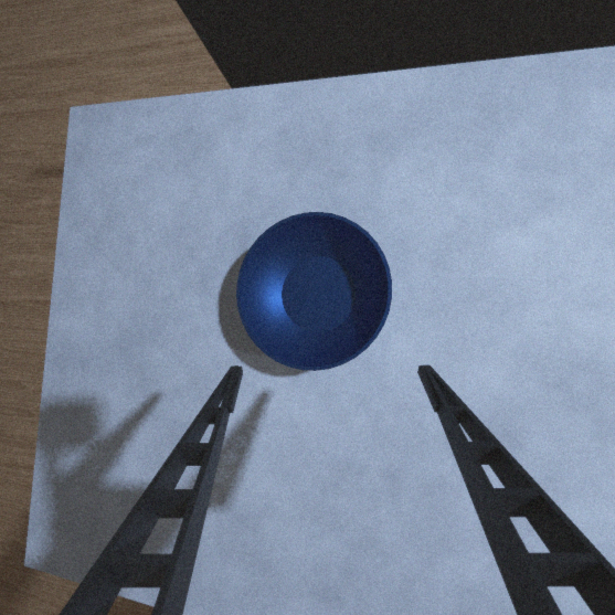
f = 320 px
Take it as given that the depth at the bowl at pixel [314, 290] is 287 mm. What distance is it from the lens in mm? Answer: 287 mm
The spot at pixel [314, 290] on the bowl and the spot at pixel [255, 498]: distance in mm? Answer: 198 mm
